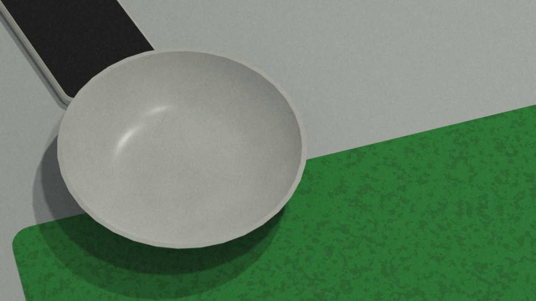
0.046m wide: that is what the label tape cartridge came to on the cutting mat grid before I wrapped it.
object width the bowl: 0.147m.
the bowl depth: 0.858m.
